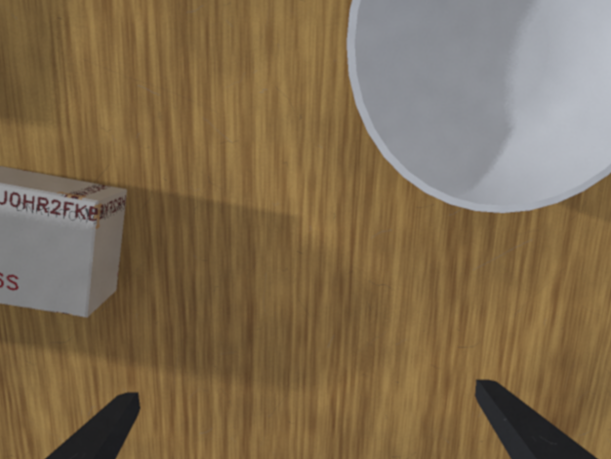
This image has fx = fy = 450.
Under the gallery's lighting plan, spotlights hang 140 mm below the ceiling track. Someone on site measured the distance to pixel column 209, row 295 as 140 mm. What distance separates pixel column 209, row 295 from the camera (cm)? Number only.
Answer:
14
